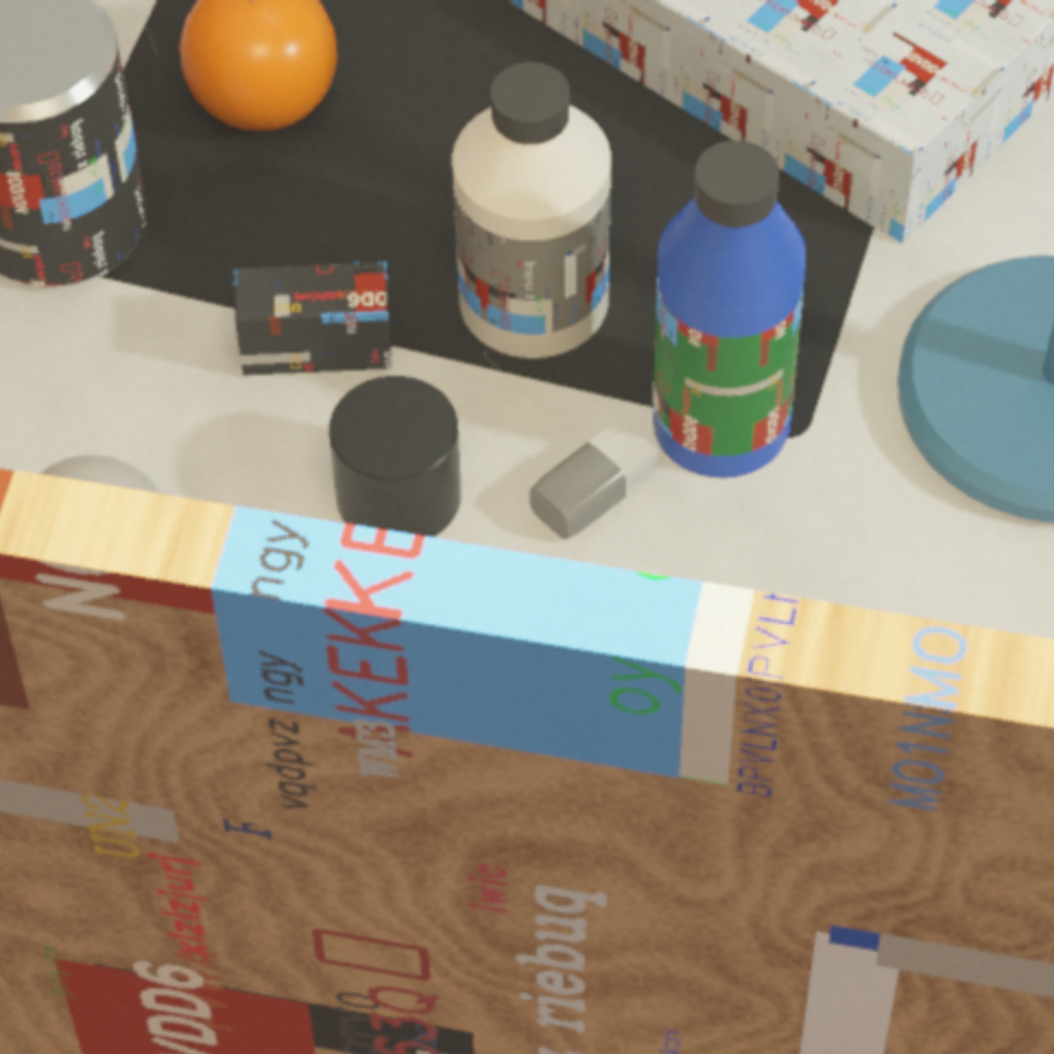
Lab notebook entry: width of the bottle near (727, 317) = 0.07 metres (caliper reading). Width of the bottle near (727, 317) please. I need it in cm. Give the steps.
Physical size ≈ 7.0 cm (your figure)
There's nothing to calculate: the width is 7.0 cm.
